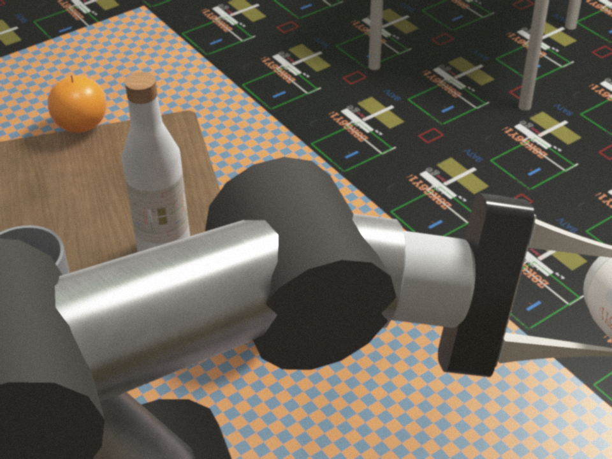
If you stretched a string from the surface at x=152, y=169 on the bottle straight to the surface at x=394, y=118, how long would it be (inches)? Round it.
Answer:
55 inches.
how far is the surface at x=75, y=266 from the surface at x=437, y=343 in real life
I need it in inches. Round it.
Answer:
16 inches.
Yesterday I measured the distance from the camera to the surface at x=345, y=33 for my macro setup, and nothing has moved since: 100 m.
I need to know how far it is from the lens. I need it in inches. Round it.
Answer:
I think there's been a mix-up: it looks like 104 inches, not 100 m.
